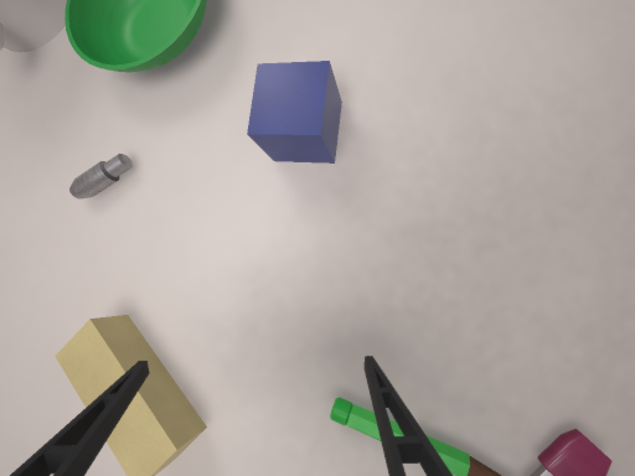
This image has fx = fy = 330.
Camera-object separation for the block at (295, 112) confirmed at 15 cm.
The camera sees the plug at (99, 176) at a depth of 20 cm.
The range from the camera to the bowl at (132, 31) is 22.1 cm.
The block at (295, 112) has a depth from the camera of 15 cm.
